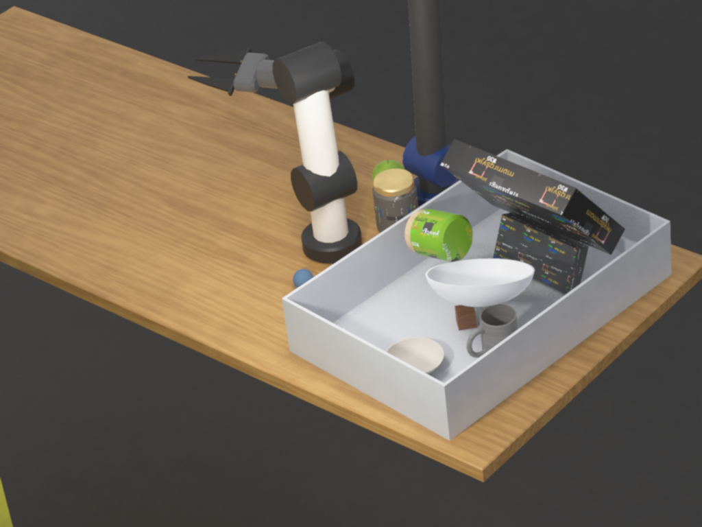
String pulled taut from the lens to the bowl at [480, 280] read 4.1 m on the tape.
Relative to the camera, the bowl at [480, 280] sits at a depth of 4.1 m.
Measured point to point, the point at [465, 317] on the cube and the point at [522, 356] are 0.19 m apart.
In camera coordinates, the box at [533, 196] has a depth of 3.98 m.
